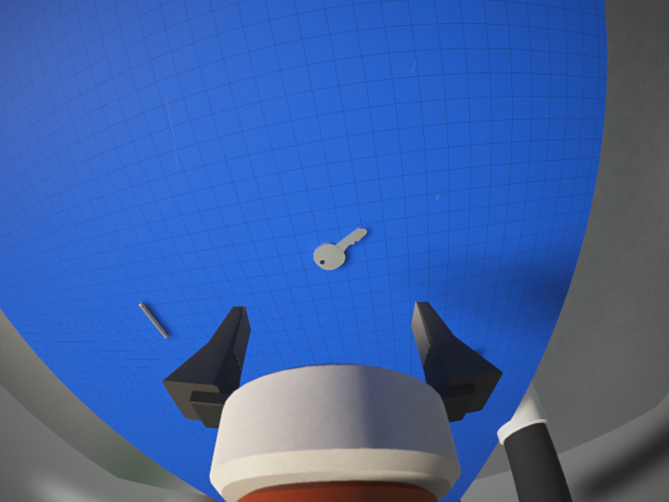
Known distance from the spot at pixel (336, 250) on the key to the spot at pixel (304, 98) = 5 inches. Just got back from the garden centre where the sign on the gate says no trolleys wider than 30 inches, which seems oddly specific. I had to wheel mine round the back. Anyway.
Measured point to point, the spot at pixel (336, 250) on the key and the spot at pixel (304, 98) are 5 inches apart.
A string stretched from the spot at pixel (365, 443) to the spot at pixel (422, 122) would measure 8 inches.
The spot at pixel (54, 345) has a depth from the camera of 15 inches.
